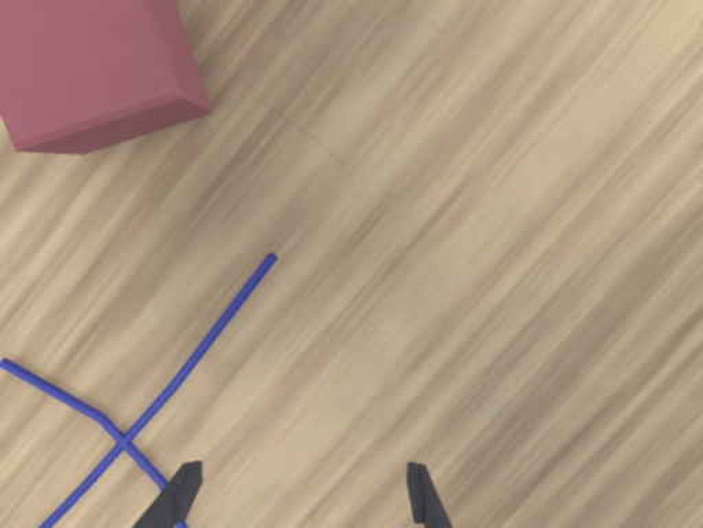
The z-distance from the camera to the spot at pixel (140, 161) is 16.9cm.
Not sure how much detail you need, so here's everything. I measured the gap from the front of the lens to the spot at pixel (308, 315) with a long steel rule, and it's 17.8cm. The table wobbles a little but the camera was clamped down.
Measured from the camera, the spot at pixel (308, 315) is 17.8cm away.
